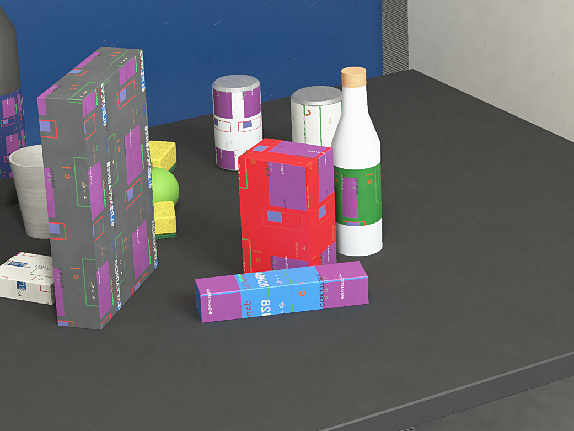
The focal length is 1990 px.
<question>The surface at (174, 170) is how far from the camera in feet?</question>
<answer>9.1 ft</answer>
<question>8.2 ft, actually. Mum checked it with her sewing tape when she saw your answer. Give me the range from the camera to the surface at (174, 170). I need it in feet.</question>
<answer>8.2 ft</answer>
